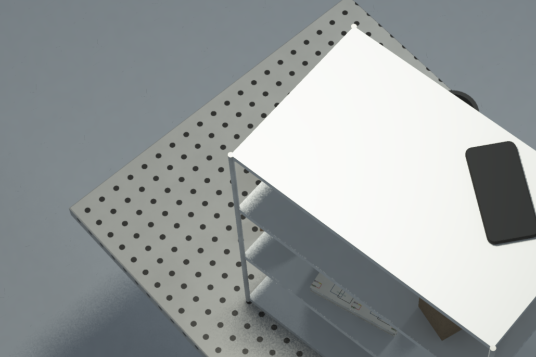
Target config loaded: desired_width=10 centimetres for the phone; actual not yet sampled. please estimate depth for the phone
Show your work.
Real size ≈ 7.3 cm
Endpoints: (476, 199), (526, 186)
Apparent size = √((526 − 476)² + (199 − 186)²) = 52 px
Focal length ≈ 1670 px
Distance = focal length × real size / apparent size = 1670 × 7.3 / 52 = 234.4 cm
